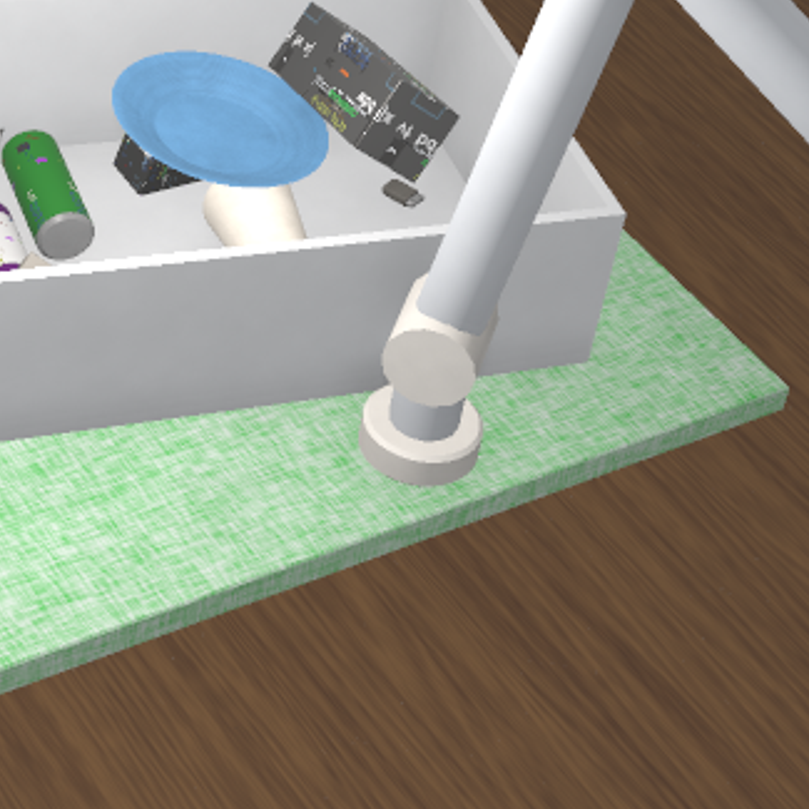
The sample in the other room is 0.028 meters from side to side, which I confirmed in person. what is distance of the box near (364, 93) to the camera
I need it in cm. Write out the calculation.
Actual size ≈ 7.9 cm
Endpoints: (333, 126), (392, 58)
Apparent size = √((392 − 333)² + (126 − 58)²) = 90 px
Focal length ≈ 2570 px
Distance from the camera = focal length × actual size / apparent size = 2570 × 7.9 / 90 = 225.6 cm
